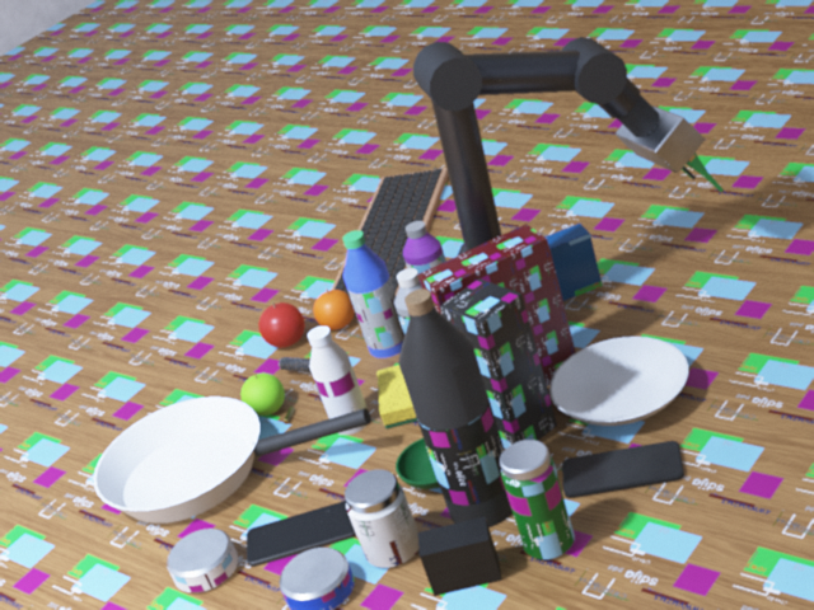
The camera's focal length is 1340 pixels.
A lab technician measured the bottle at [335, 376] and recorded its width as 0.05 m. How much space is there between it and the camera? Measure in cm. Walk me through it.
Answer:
Real size ~ 5.0 cm (from the question)
Endpoints: (315, 377), (351, 364)
Size in pixels = sqrt((351 - 315)**2 + (377 - 364)**2) = 38 px
Distance = focal length * real size / size in pixels = 1340 * 5.0 / 38 = 176.3 cm
